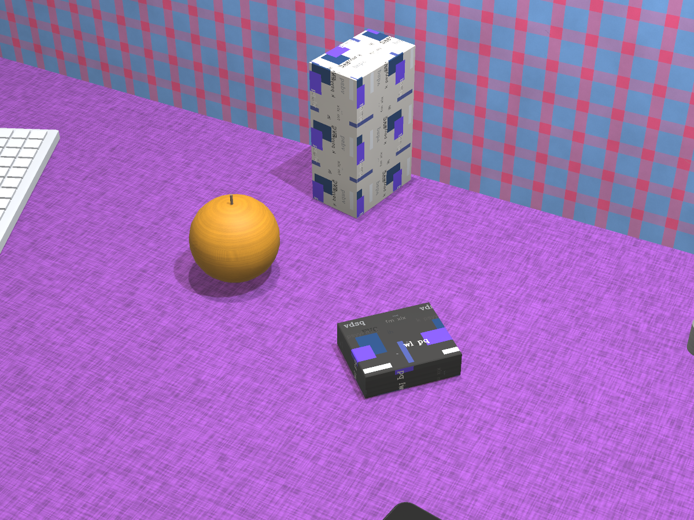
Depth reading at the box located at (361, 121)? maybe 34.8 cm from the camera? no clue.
110.1 cm

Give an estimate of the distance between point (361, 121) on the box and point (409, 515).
40.8 cm

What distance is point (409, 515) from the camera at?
85.1 cm

